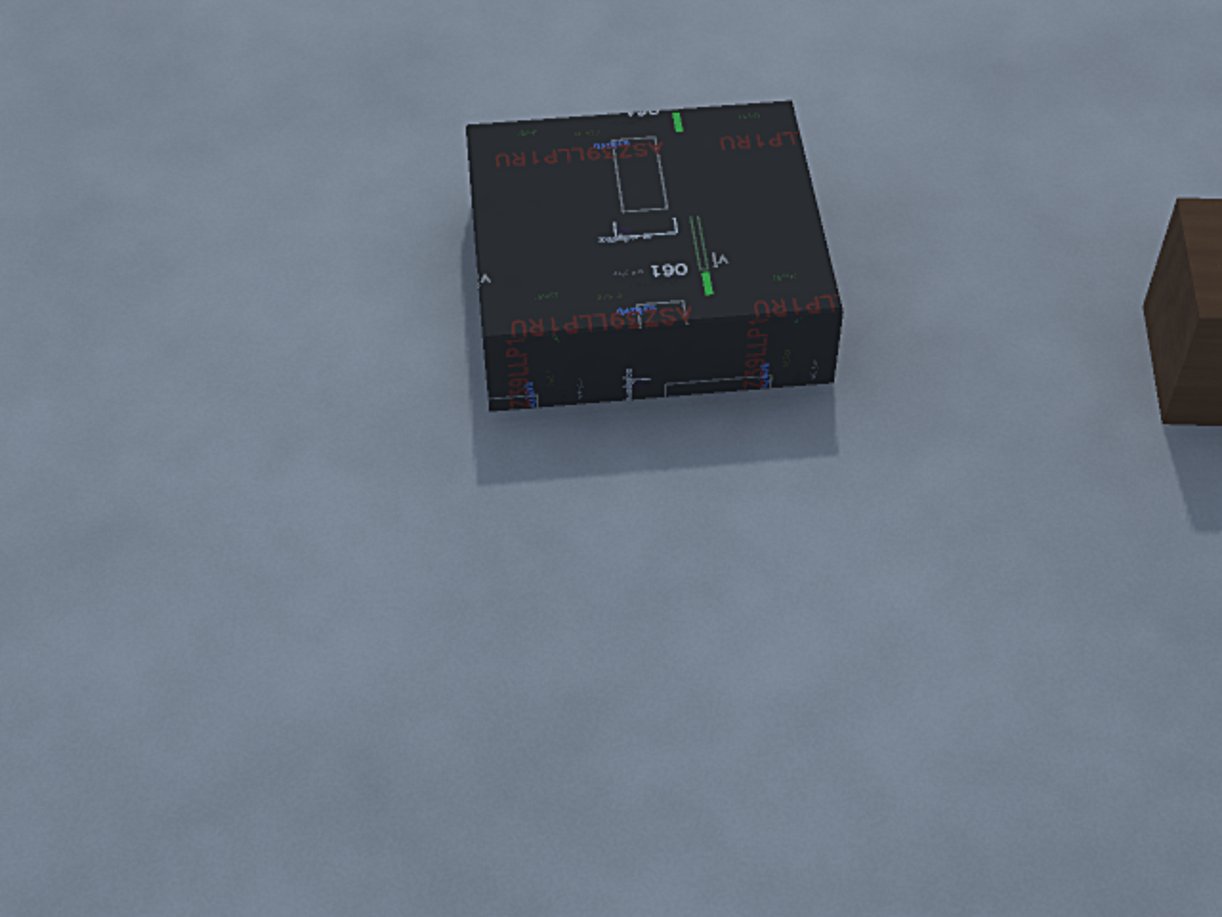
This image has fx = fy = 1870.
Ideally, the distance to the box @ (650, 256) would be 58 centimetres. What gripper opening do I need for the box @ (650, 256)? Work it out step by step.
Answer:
Depth ≈ 45.2 cm
Edges: (478, 268), (825, 239)
Apparent span = √((825 − 478)² + (268 − 239)²) = 348 px
True span = depth × apparent span / focal length = 45.2 × 348 / 1870 = 8.4 cm
